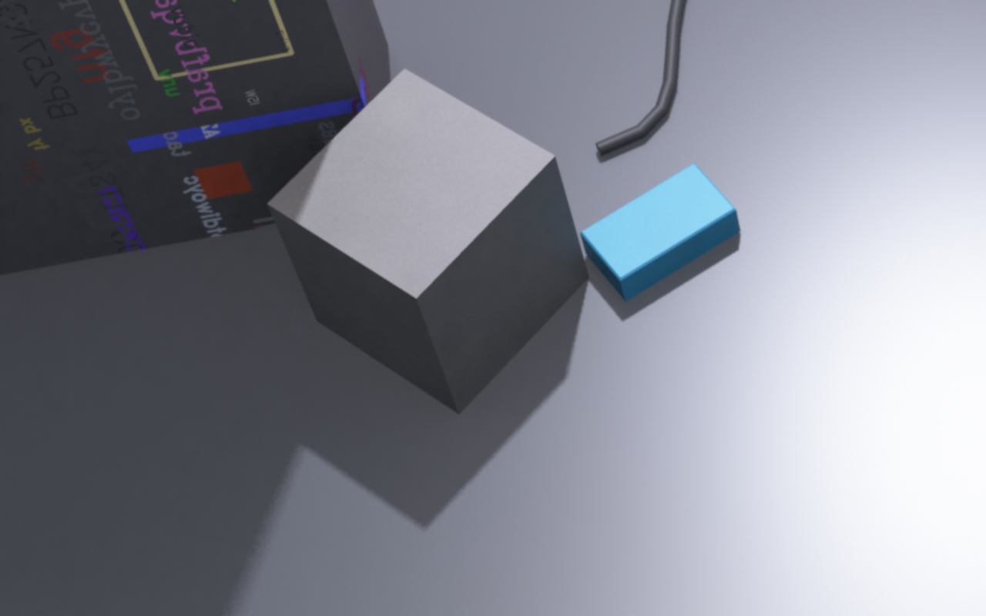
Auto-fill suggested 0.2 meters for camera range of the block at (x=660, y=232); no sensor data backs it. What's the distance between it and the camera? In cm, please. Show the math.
Real size ~ 2.1 cm
Opposite edges: (639, 196), (682, 267)
Size in the image = sqrt((682 - 639)**2 + (267 - 196)**2) = 83 px
Focal length ~ 2840 px
Depth = focal length * real size / size in the image = 2840 * 2.1 / 83 = 71.9 cm
